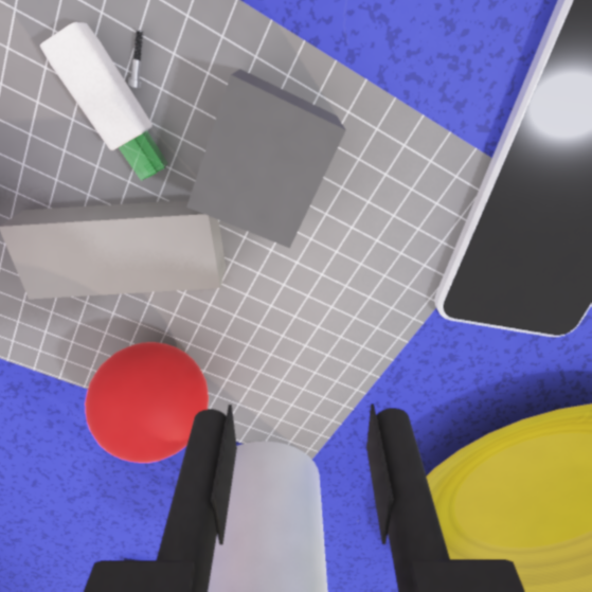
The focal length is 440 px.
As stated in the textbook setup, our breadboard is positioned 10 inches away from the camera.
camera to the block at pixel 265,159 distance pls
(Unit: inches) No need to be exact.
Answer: 6
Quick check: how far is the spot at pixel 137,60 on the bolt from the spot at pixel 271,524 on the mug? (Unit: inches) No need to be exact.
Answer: 9
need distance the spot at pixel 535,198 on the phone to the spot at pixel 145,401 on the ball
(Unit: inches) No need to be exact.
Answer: 7
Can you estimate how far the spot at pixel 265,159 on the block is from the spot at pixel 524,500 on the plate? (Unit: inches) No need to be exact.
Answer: 11
